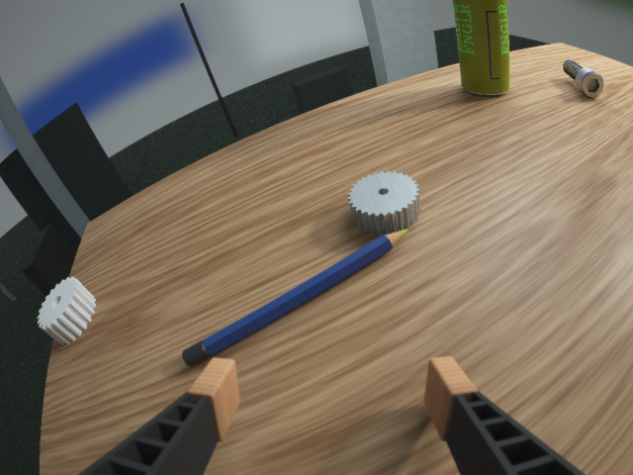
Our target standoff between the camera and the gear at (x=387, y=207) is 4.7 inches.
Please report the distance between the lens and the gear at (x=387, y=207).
6.4 inches
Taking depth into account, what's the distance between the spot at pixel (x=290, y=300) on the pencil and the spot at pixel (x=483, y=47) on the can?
10.7 inches
